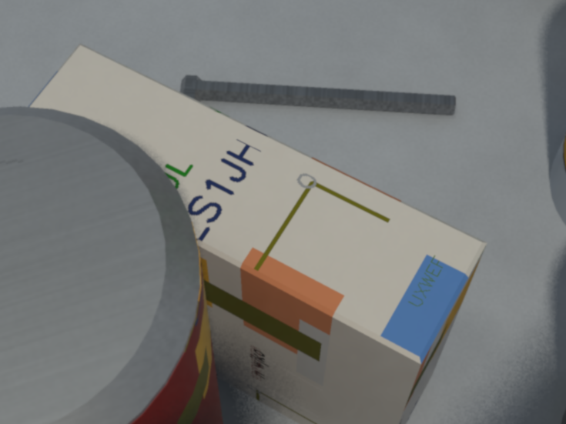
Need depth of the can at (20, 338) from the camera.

4.9 inches

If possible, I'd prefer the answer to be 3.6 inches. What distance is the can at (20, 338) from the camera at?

4.9 inches

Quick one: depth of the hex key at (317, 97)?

11.7 inches

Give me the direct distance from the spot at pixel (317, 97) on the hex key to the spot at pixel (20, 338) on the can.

7.2 inches

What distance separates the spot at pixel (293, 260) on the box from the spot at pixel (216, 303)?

1.2 inches

